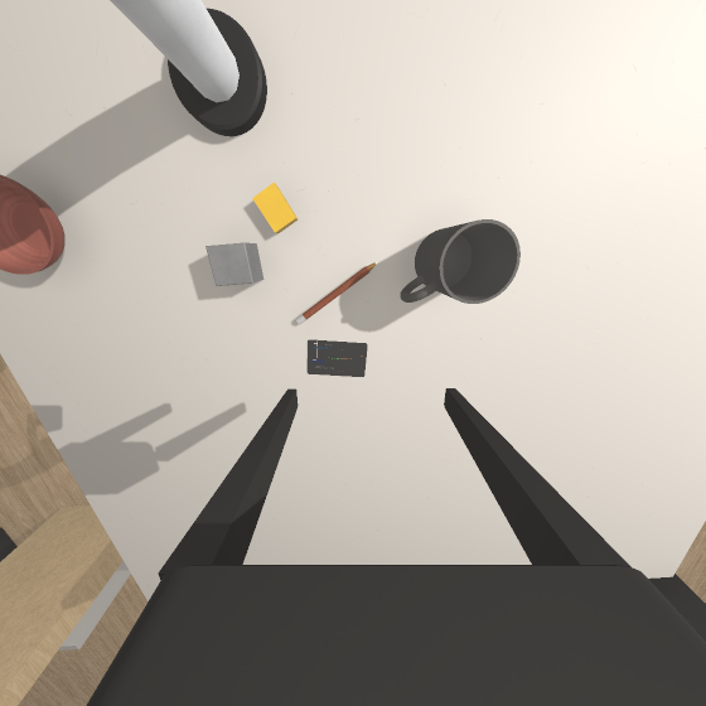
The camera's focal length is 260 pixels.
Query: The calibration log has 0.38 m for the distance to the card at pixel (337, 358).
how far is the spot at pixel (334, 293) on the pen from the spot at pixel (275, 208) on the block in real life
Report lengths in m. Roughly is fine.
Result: 0.11 m
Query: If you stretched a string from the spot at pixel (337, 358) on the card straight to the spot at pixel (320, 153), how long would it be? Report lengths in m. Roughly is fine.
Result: 0.25 m
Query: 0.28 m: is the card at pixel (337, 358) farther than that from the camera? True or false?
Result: true
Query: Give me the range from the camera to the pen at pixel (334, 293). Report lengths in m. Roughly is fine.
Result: 0.34 m
